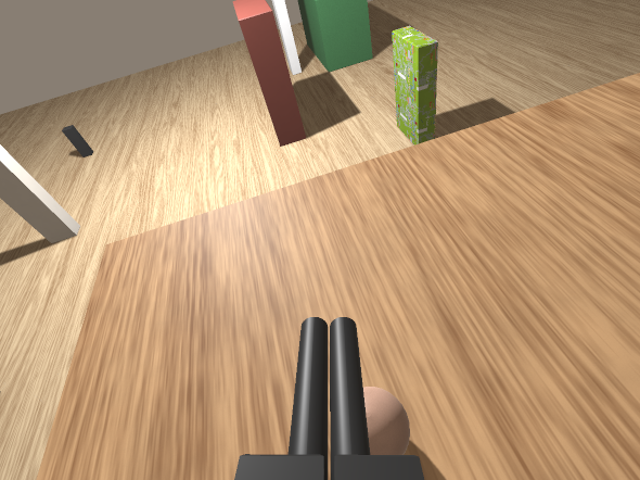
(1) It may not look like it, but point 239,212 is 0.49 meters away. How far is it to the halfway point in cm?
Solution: 24.5 centimeters.
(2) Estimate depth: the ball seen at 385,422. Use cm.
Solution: Roughly 22.3 centimeters.
